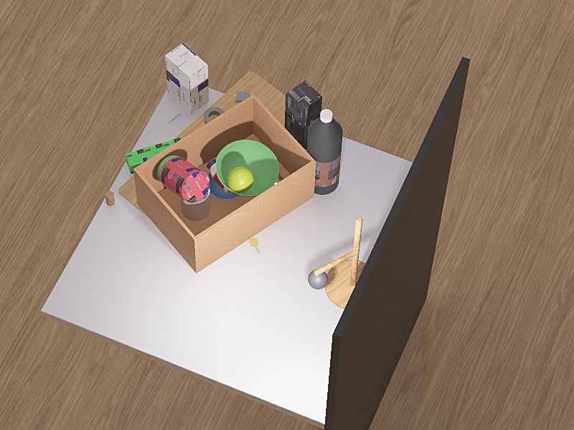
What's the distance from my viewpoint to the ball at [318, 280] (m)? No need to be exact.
4.2m
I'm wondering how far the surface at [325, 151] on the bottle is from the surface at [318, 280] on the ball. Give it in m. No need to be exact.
0.4m
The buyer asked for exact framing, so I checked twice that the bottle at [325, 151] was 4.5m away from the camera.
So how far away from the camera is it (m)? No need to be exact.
4.5m
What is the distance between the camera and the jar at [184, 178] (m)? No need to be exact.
4.5m
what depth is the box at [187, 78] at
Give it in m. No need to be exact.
4.7m
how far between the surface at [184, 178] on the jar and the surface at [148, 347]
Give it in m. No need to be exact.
0.4m
